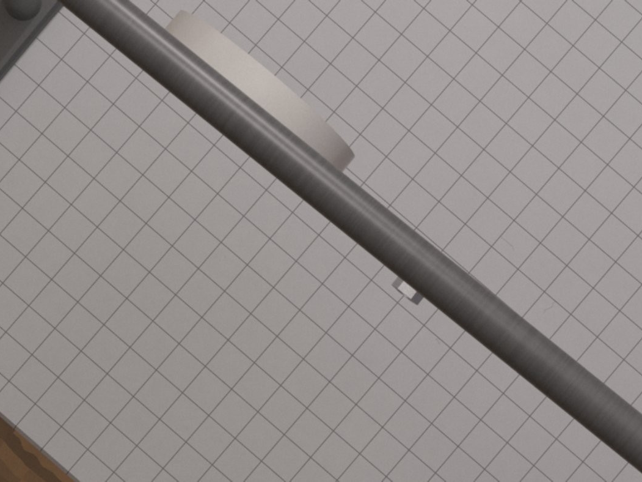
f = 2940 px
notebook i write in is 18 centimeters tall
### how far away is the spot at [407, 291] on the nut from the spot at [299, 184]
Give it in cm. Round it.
12 centimeters.

